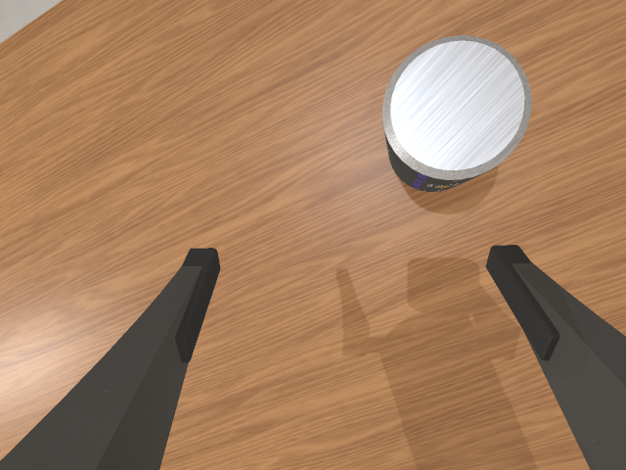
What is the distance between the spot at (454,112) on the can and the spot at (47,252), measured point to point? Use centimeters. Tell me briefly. Just about 38.2 centimeters.
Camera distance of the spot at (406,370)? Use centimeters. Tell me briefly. 31.3 centimeters.
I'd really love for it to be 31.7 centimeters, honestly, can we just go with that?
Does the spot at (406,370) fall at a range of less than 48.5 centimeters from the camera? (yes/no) yes
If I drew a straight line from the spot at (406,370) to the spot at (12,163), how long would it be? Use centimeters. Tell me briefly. About 40.9 centimeters apart.
